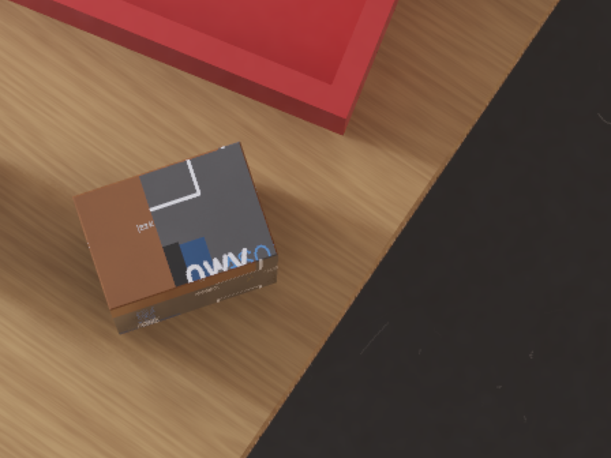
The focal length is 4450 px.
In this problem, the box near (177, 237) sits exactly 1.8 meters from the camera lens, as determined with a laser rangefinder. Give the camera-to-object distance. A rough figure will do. It's 1.8 meters away.
